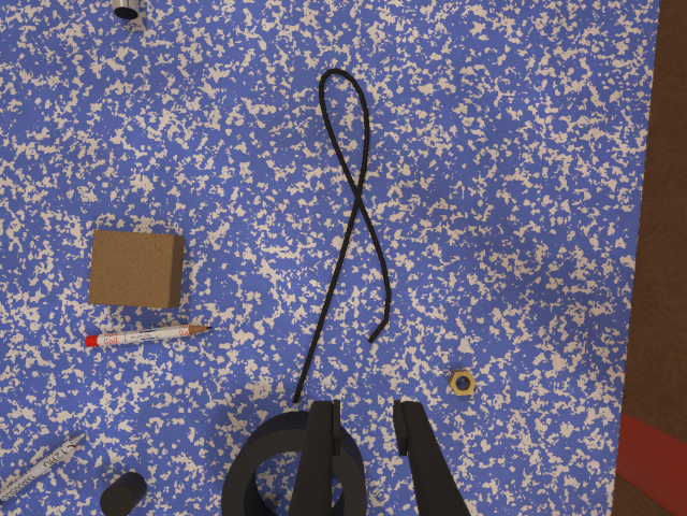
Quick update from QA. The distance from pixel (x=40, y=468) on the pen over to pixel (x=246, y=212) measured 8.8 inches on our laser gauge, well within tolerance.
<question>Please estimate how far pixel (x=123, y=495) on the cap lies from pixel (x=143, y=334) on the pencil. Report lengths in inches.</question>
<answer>4.1 inches.</answer>
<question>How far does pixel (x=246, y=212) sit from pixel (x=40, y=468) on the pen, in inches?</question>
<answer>8.8 inches.</answer>
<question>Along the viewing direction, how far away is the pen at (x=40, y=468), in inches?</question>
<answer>12.7 inches.</answer>
